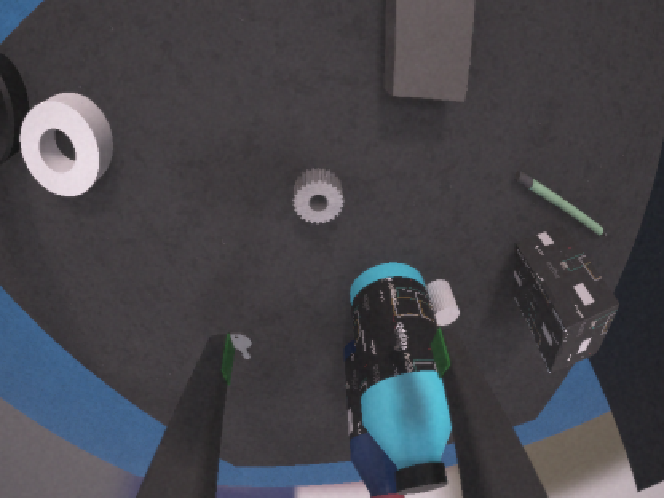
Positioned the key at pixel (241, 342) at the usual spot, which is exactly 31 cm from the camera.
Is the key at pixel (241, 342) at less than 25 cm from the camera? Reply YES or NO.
NO
